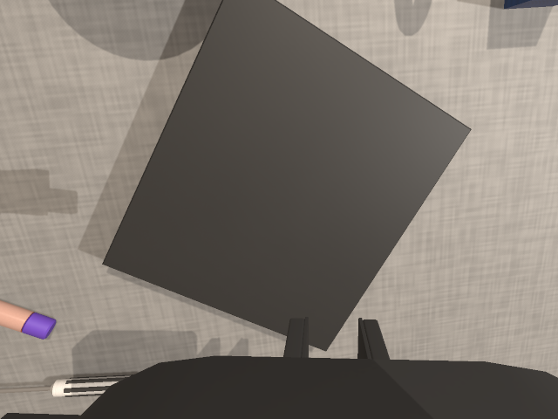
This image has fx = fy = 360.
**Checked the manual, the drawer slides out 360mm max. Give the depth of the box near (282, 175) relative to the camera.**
about 207mm

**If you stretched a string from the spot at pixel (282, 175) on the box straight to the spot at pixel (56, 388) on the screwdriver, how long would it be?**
about 212mm

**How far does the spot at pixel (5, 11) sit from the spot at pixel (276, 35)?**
about 139mm

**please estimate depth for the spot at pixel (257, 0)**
about 179mm

